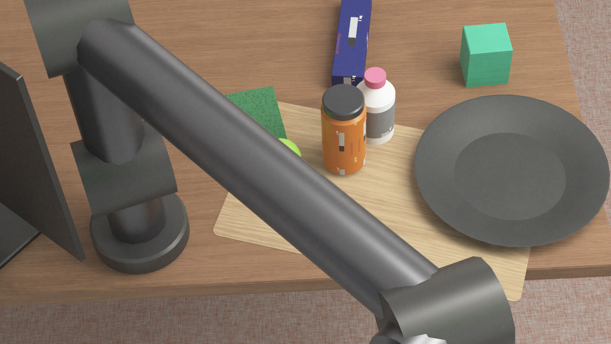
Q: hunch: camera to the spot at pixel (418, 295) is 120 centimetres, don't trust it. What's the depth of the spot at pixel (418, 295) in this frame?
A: Close to 107.7 centimetres.
